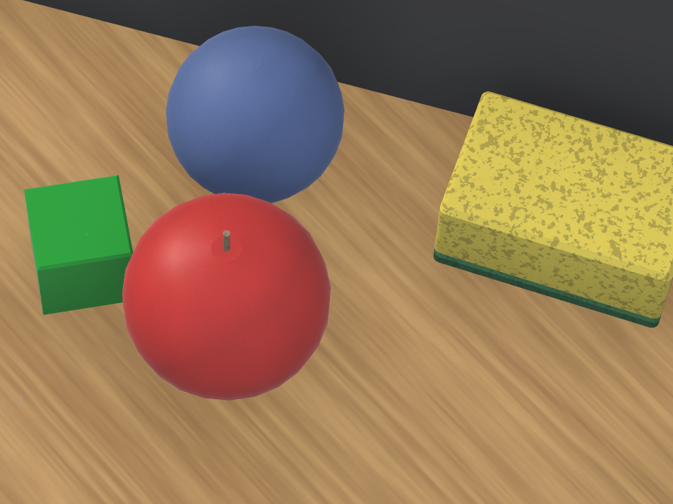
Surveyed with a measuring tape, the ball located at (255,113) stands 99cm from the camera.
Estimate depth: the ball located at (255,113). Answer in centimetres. 99 cm
